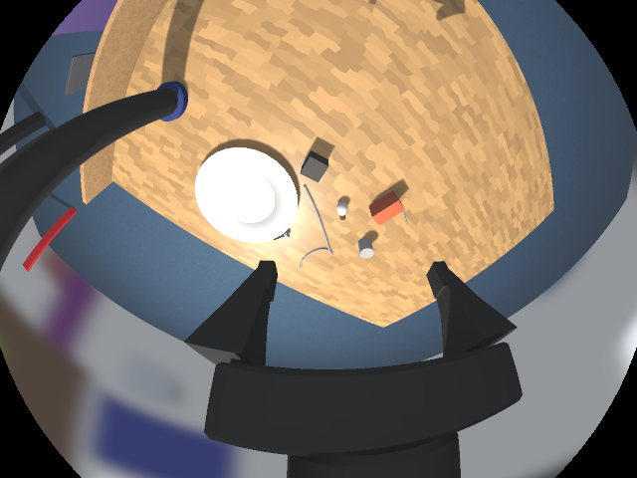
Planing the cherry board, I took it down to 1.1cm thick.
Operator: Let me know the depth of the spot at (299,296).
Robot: 191cm
